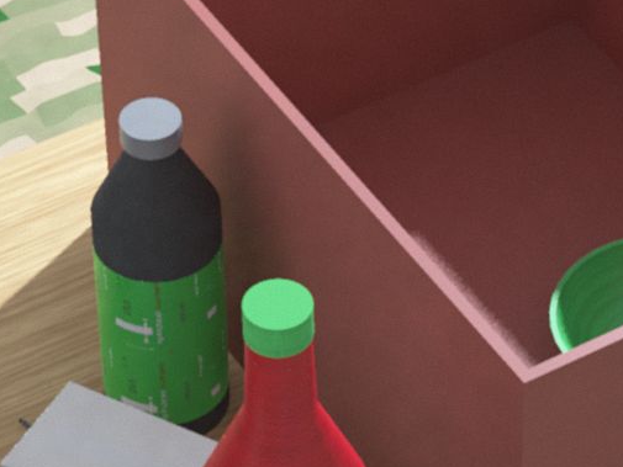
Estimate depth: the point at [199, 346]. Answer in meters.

2.01

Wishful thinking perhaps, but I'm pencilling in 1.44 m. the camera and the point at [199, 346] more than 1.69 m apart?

Yes

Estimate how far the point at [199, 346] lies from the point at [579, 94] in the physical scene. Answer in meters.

0.33

